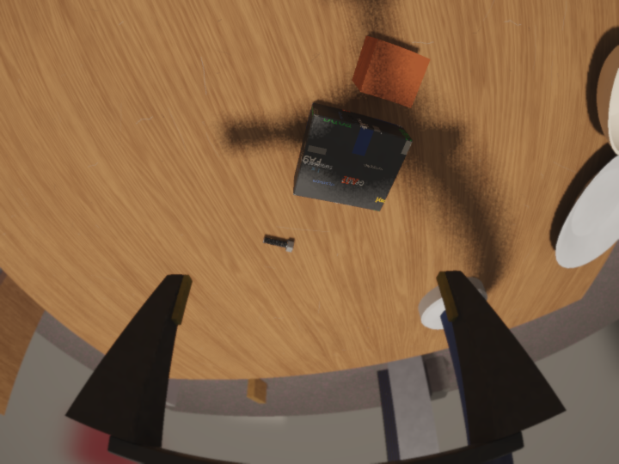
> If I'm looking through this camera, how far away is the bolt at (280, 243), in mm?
244 millimetres
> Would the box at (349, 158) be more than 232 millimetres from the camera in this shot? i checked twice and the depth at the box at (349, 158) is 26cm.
yes
